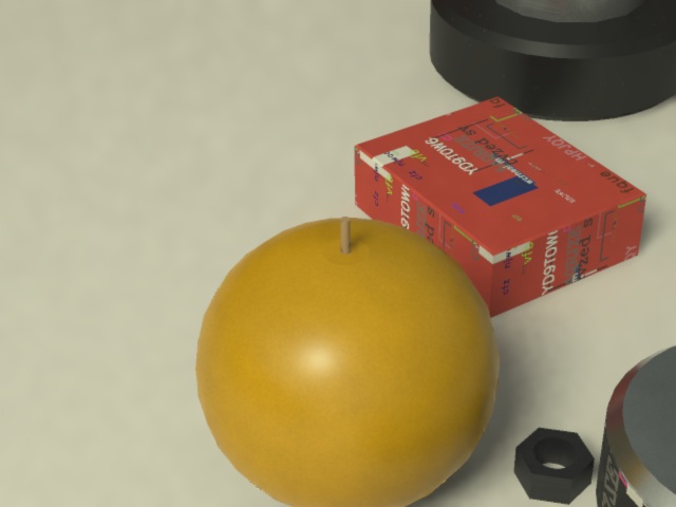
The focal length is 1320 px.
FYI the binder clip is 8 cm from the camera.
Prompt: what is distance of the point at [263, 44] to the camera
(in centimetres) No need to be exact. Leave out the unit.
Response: 61

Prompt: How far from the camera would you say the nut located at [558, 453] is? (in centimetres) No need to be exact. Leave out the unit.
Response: 38

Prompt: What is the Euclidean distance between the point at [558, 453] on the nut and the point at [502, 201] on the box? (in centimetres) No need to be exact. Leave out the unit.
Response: 10

